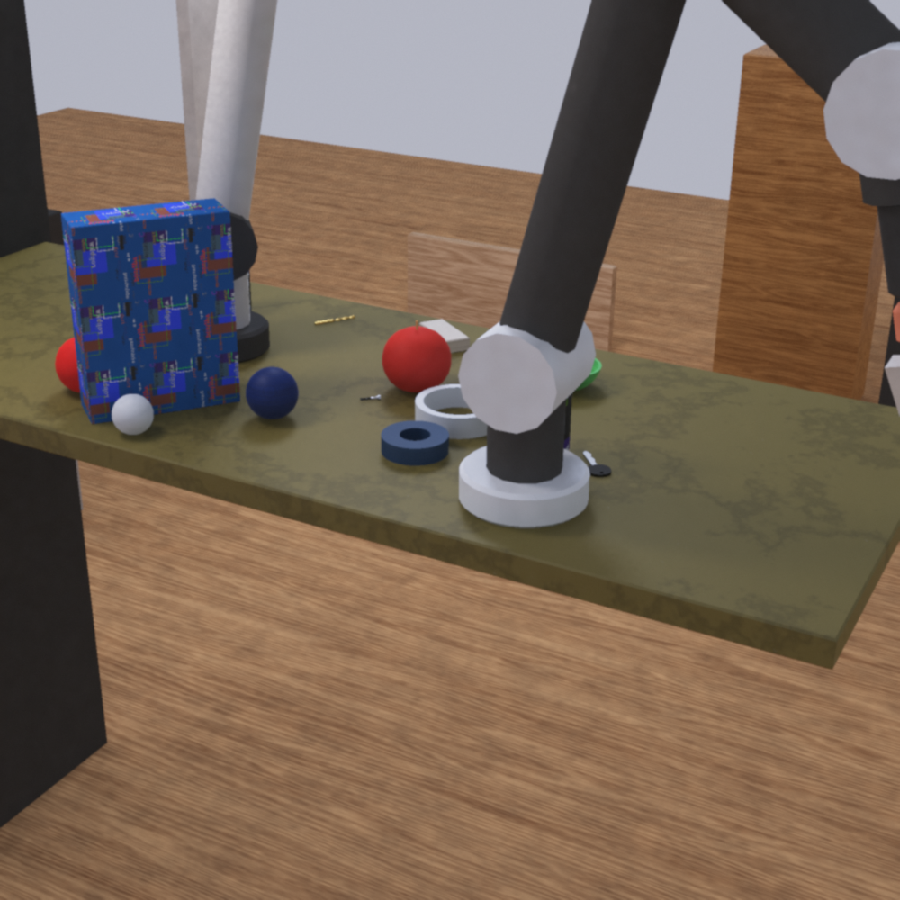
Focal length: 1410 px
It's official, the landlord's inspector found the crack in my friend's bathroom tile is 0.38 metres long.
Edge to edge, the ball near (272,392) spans 0.06 metres.
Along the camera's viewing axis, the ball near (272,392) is 1.49 metres out.
